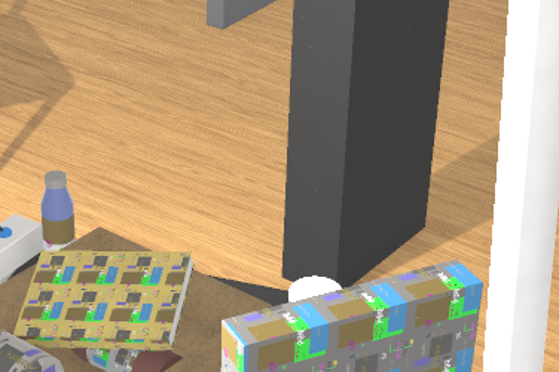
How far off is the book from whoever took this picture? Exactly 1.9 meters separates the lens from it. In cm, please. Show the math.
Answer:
Distance from the camera = 190.0 cm (your figure)
No estimate is needed, so the answer is 190.0 cm.
